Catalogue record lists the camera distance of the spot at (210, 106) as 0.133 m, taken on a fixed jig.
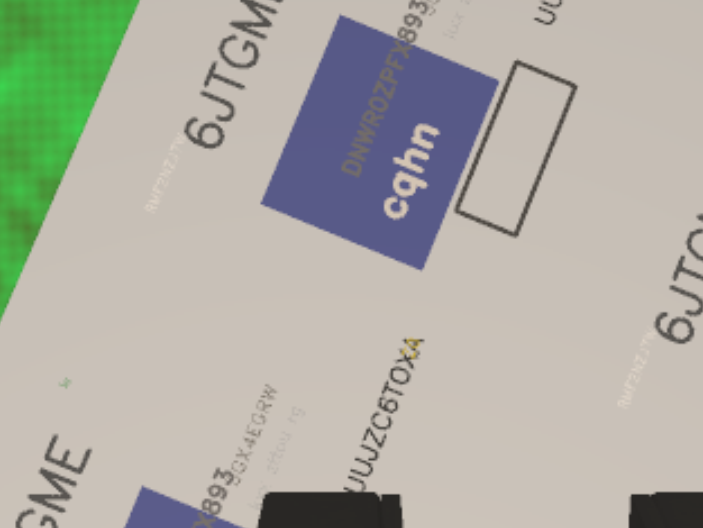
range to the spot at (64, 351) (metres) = 0.131
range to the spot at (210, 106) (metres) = 0.133
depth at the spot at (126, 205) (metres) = 0.132
